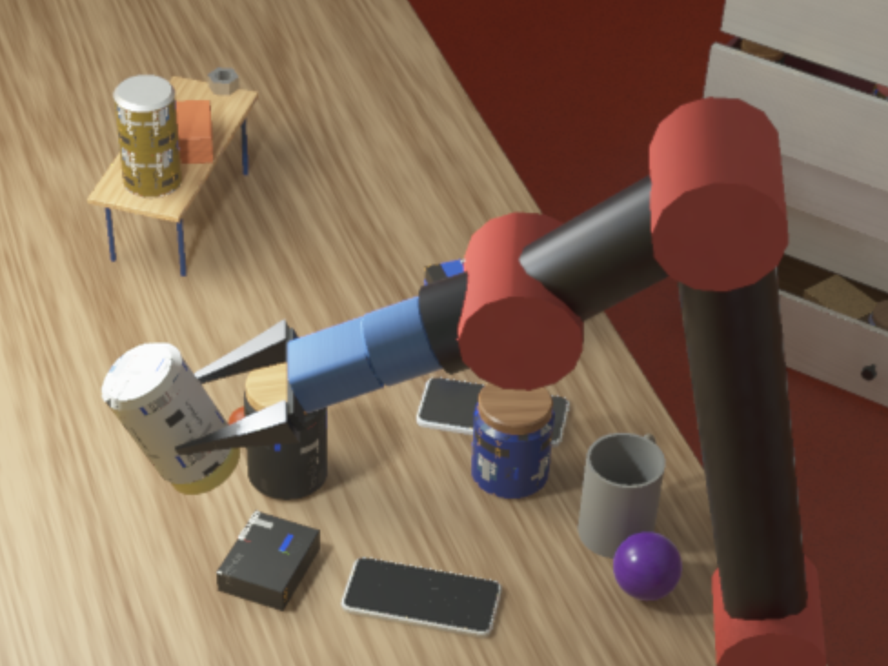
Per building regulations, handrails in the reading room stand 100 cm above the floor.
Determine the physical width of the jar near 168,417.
Around 7 cm.

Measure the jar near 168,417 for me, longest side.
Around 13 cm.

